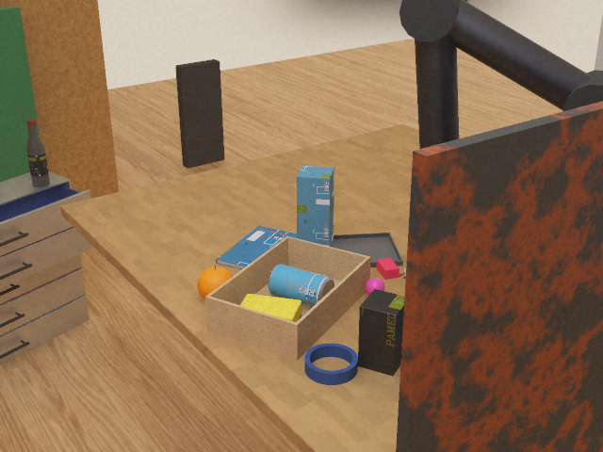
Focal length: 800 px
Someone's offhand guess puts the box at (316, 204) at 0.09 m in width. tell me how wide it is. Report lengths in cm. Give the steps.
Depth ≈ 171.1 cm
Endpoints: (297, 206), (333, 206)
Size in the image = 333 - 297 = 36 px
Physical size = depth · size in the image / focal length = 171.1 · 36 / 800 = 7.7 cm
